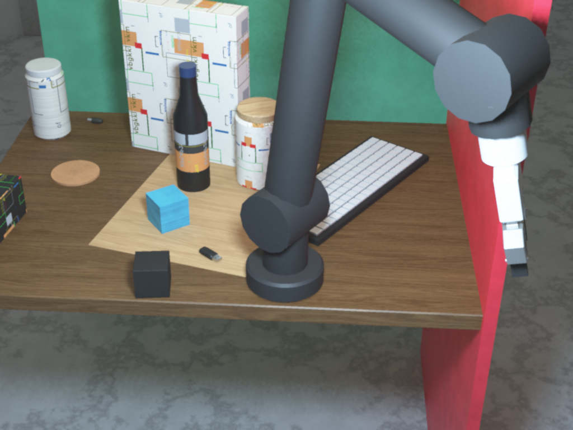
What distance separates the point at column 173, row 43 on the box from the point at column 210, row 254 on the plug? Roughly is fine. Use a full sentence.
The segment joining the point at column 173, row 43 on the box and the point at column 210, row 254 on the plug has a length of 41 centimeters.
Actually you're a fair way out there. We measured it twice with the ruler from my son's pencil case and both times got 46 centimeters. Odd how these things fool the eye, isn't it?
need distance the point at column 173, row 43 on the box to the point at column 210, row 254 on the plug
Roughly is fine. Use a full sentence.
From the point at column 173, row 43 on the box to the point at column 210, row 254 on the plug it is 46 centimeters.
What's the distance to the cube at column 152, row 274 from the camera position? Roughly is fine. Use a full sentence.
The distance between the lens and the cube at column 152, row 274 is 154 centimeters.
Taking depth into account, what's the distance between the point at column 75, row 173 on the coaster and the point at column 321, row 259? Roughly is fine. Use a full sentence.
Measured point to point, the point at column 75, row 173 on the coaster and the point at column 321, row 259 are 61 centimeters apart.
